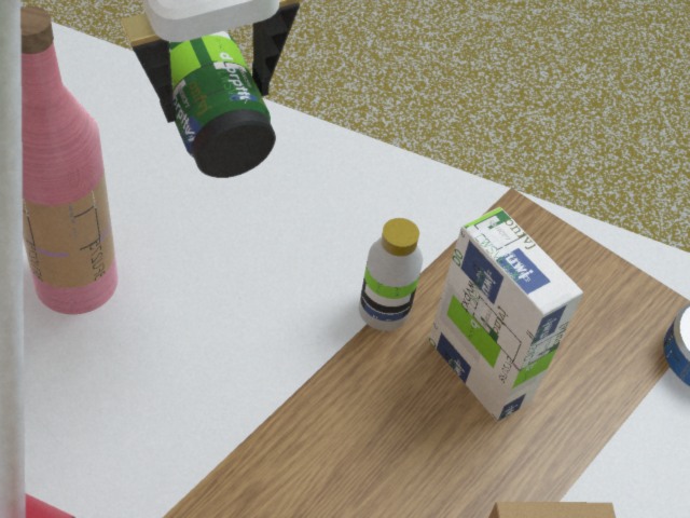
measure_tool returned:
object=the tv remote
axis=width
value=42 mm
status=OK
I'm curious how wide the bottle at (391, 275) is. 43 mm.
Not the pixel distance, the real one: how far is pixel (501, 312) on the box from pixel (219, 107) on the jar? 263 mm.
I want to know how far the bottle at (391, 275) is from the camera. 867 mm.
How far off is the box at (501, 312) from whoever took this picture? 797 mm.
